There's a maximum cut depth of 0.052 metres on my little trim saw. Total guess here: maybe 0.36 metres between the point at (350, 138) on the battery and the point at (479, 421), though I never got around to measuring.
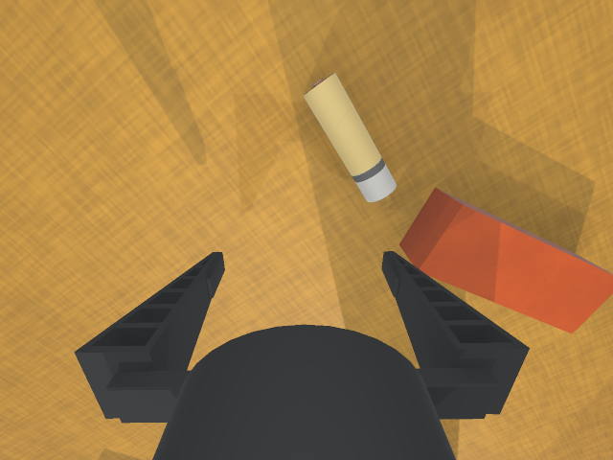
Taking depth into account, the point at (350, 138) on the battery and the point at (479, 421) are 0.272 metres apart.
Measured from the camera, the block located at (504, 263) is 0.157 metres away.
